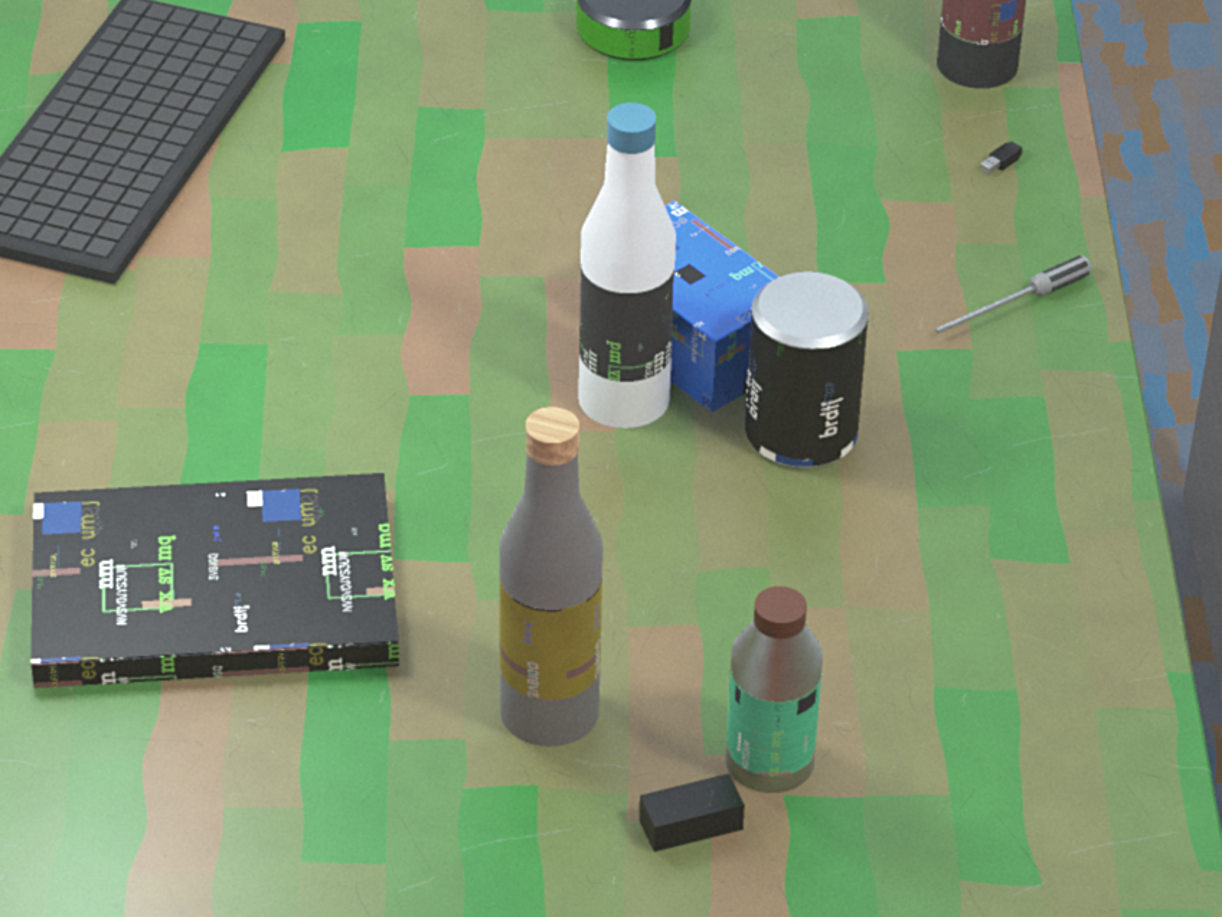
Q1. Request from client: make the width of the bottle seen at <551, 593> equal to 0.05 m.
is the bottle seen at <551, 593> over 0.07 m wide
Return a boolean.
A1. false

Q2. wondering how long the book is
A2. 0.22 m

